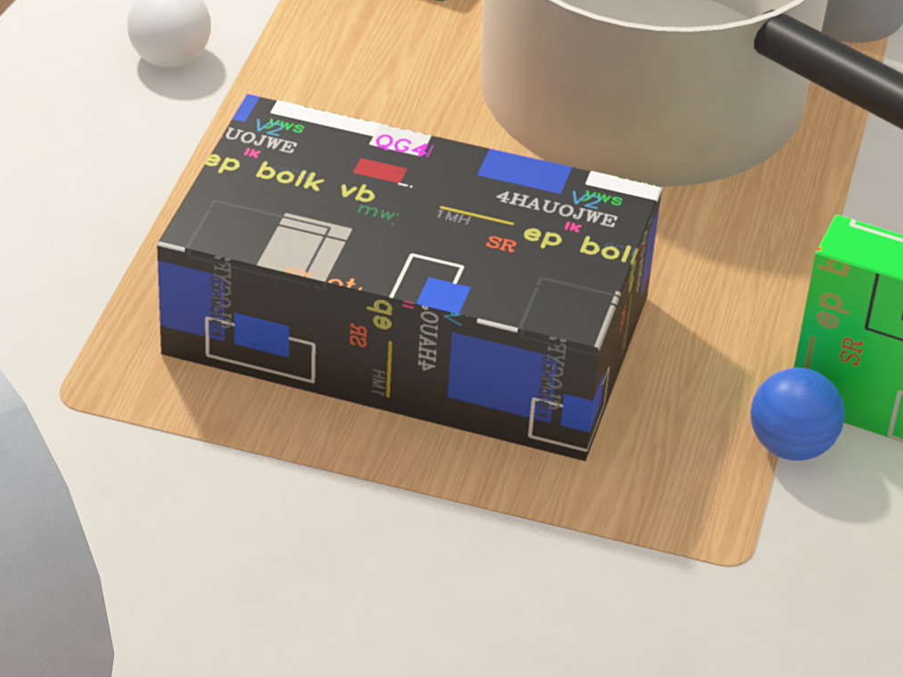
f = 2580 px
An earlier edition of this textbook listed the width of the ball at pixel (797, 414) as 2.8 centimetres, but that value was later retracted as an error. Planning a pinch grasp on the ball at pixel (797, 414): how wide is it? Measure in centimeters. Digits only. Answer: 3.9
